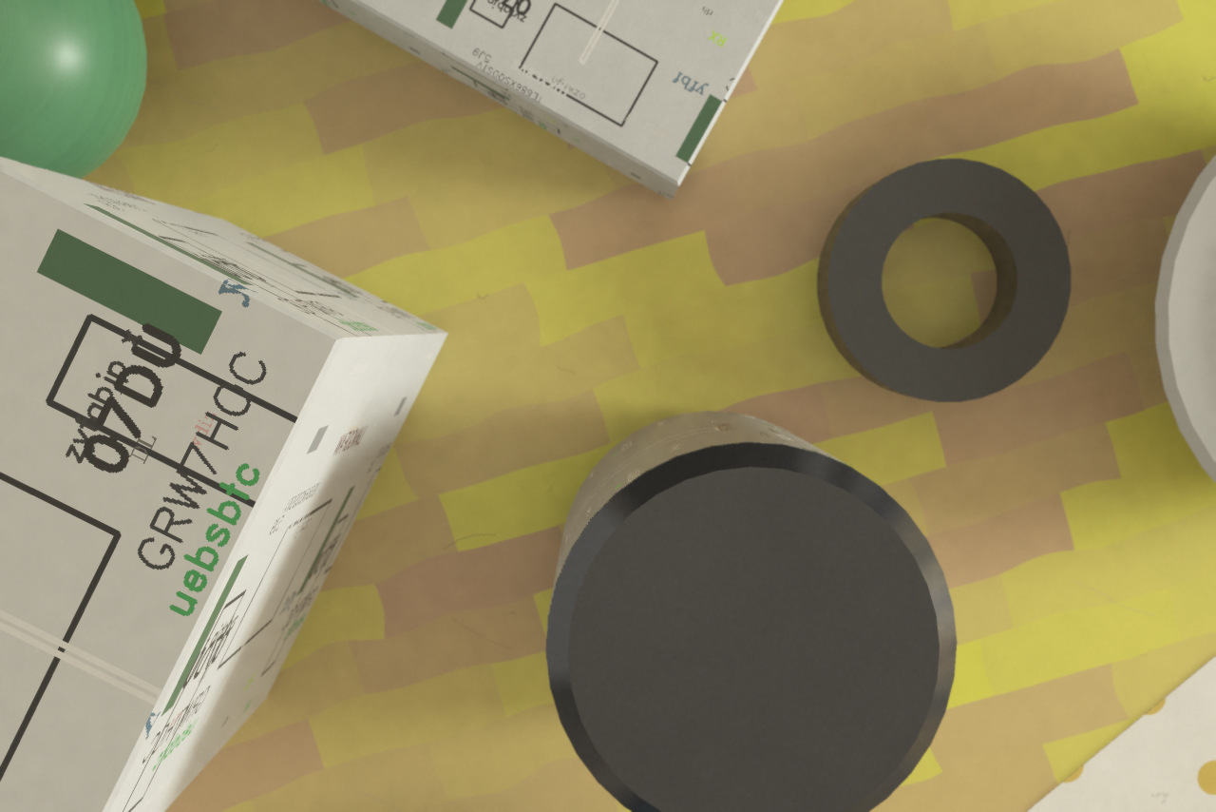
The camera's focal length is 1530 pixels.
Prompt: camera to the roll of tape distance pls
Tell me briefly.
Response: Roughly 35.9 cm from the viewpoint.

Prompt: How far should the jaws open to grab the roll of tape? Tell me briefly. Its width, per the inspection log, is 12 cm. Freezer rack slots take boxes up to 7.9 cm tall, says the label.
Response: You said it's 12 cm.

